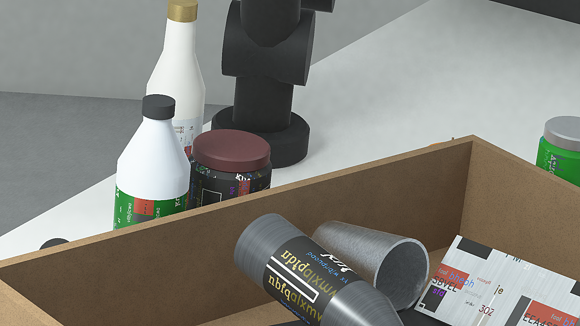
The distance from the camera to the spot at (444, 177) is 199 cm.
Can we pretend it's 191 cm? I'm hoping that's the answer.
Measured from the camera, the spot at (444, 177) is 199 cm away.
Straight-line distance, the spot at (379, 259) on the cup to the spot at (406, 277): 7 cm.
